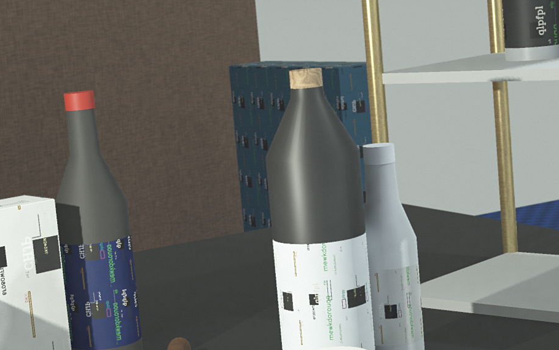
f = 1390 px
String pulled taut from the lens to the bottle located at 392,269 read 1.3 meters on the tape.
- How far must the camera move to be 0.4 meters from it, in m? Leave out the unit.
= 0.9
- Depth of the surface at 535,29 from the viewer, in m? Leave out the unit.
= 1.6
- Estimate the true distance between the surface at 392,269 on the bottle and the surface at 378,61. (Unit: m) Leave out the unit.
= 0.4
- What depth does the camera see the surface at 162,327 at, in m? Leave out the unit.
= 1.6
